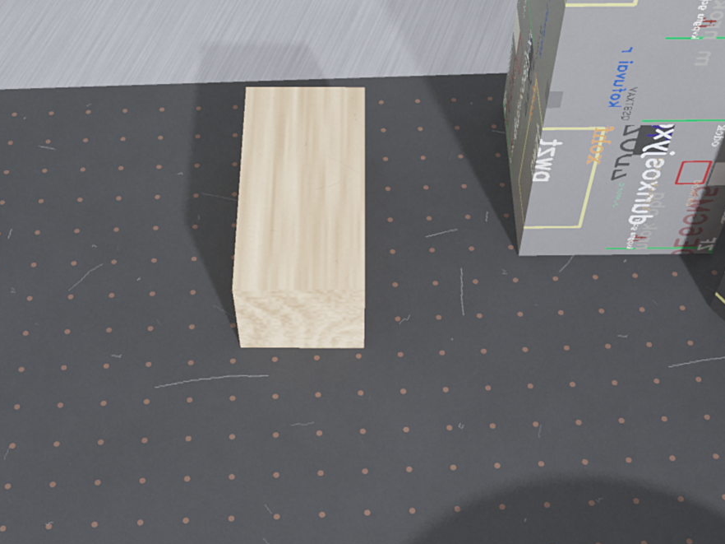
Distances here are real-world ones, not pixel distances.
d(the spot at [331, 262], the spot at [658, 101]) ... 0.115 m
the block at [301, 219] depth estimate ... 0.427 m
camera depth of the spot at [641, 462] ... 0.418 m
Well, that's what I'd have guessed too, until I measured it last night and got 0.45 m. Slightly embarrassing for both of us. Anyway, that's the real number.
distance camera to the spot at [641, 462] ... 0.45 m
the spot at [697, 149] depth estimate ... 0.446 m
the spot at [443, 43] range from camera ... 0.564 m
